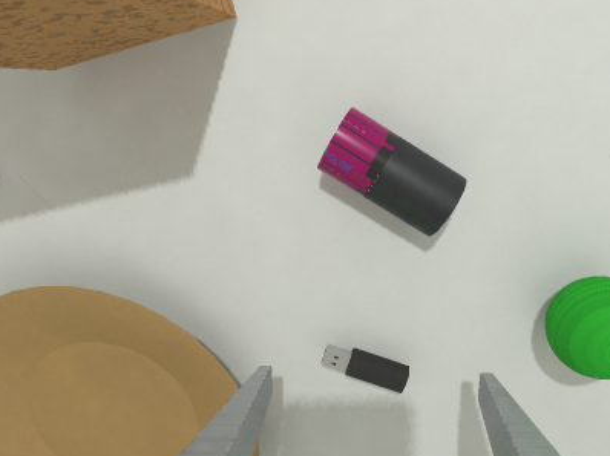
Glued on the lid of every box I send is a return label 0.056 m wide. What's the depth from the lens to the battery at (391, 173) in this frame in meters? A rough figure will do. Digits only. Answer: 0.16
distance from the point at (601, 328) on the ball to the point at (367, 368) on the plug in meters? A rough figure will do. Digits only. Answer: 0.1
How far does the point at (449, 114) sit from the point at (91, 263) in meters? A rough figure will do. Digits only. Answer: 0.17
